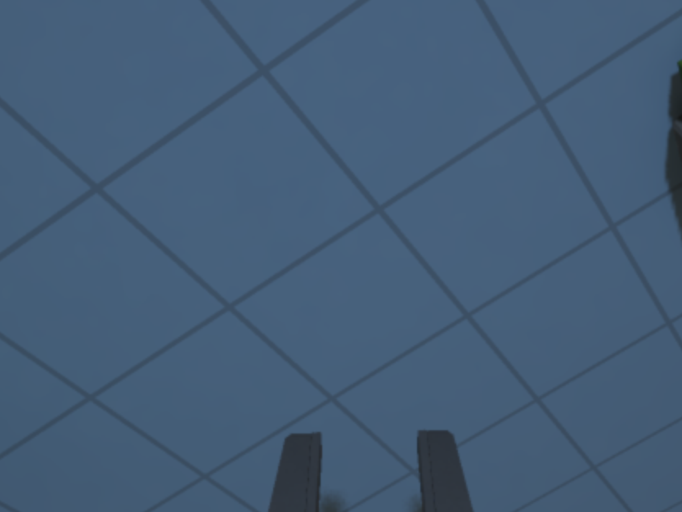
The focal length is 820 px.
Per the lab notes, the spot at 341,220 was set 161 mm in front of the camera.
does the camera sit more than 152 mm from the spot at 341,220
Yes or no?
yes

